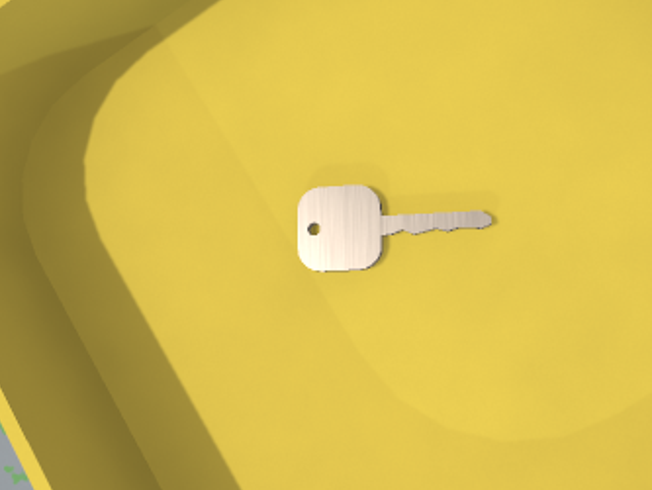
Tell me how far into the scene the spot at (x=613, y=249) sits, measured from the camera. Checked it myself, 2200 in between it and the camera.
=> Roughly 8.4 in. The 2200 in figure must have the wrong number or unit.
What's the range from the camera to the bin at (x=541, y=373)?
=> Roughly 8.4 in
